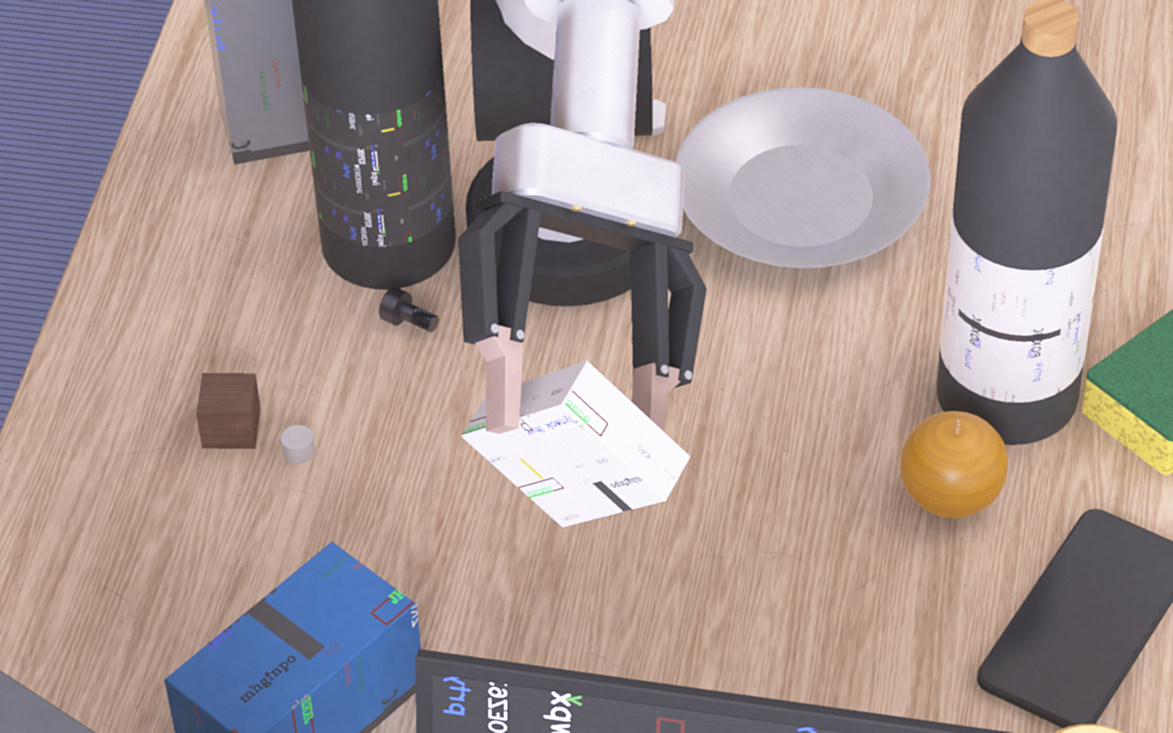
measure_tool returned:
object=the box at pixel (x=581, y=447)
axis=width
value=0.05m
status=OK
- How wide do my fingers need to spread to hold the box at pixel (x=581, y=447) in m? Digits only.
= 0.05
